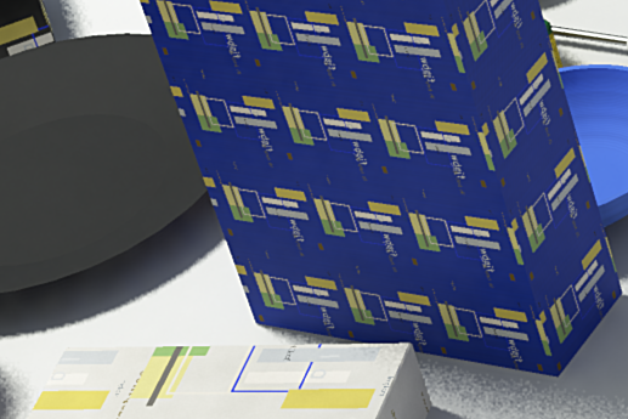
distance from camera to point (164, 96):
1.87 m
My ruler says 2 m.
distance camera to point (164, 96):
2 m
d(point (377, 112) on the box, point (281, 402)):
0.14 m
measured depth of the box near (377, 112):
1.67 m
